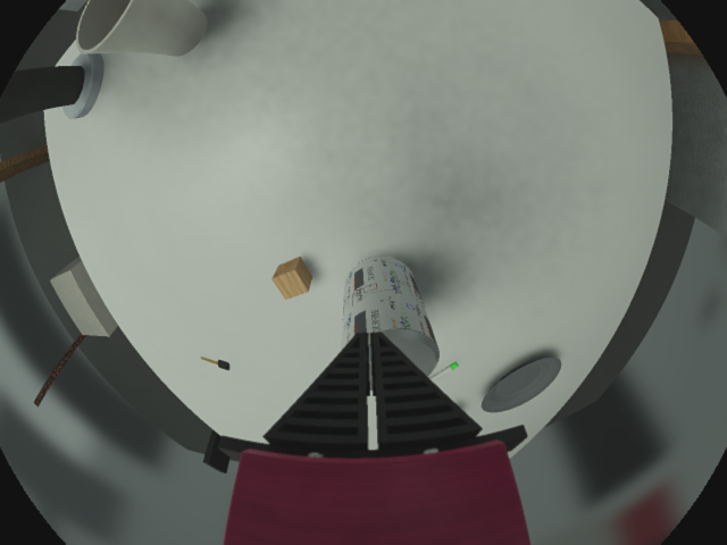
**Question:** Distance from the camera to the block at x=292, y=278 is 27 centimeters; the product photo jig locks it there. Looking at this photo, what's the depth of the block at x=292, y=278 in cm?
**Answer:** 27 centimeters.

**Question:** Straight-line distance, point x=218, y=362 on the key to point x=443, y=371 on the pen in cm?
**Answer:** 41.4 centimeters.

